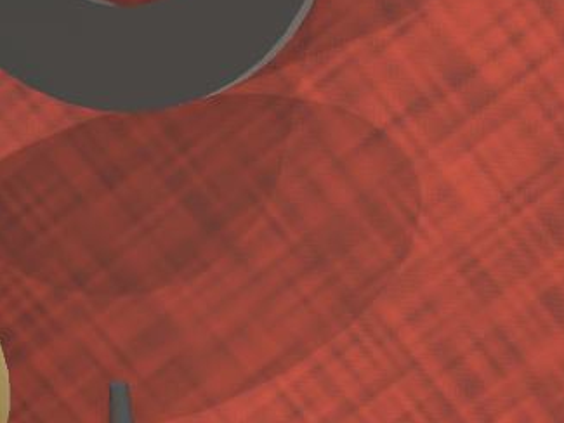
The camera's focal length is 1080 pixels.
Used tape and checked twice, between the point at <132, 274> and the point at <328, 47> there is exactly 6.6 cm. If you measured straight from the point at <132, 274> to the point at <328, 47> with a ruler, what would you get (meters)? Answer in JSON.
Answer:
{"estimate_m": 0.066}
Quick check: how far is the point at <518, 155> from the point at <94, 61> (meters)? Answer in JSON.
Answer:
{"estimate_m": 0.09}
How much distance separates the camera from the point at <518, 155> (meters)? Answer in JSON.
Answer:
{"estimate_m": 0.231}
